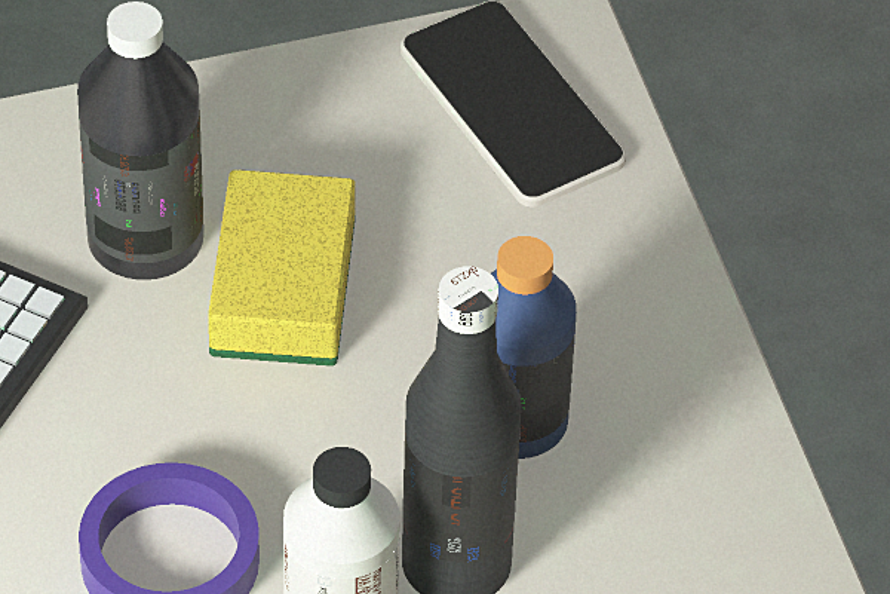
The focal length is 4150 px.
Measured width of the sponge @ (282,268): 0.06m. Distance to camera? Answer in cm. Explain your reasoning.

Actual span ≈ 6.0 cm (your figure)
Edges: (217, 259), (347, 275)
Span in pixels = sqrt((347 - 217)^2 + (275 - 259)^2) = 131 px
Distance from the camera = focal length * actual span / span in pixels = 4150 * 6.0 / 131 = 190.1 cm
